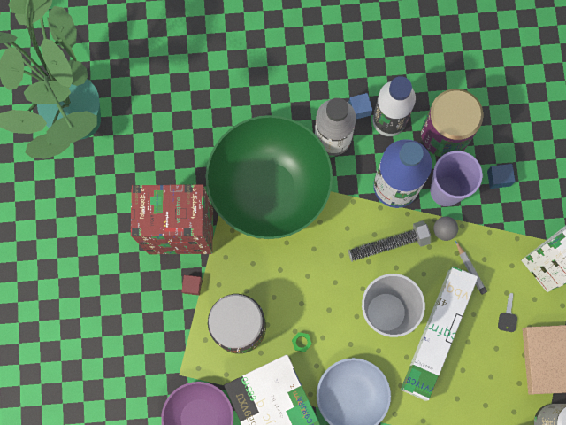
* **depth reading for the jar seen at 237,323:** 1.32 meters.
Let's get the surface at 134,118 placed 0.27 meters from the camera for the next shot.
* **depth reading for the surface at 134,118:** 1.48 meters.
